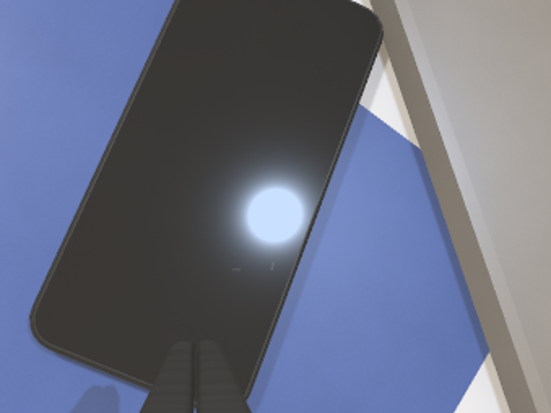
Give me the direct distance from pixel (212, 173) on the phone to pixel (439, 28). ~4.3 inches
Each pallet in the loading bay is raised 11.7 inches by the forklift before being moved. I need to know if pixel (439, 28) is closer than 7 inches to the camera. Nope
